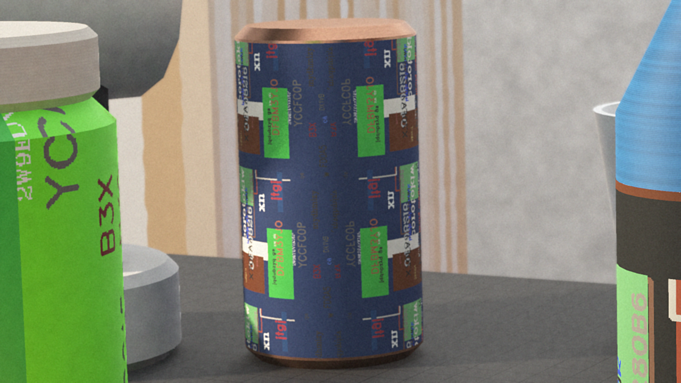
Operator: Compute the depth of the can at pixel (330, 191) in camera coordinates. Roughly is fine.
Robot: 31 in
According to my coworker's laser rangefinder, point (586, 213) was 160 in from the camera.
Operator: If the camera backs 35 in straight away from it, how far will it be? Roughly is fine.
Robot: 195 in
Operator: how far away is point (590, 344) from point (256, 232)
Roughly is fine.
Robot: 5 in
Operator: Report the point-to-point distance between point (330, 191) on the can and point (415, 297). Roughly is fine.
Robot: 2 in
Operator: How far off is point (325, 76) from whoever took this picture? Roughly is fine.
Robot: 30 in
